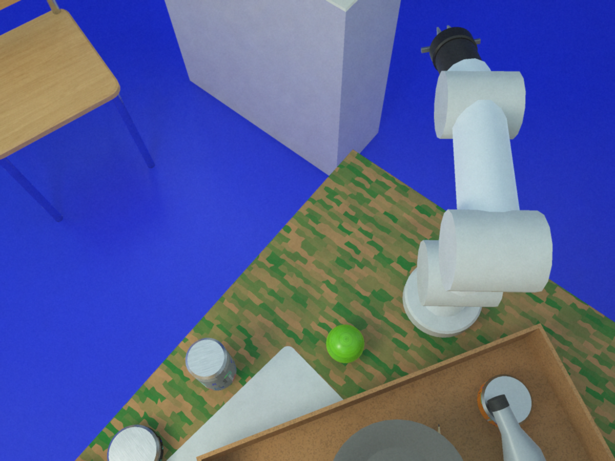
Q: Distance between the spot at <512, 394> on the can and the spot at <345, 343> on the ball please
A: approximately 28.9 cm
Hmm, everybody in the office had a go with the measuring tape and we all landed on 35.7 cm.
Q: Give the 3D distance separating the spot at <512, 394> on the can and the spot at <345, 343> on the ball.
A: 35.7 cm
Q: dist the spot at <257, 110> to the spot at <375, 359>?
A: approximately 162.8 cm
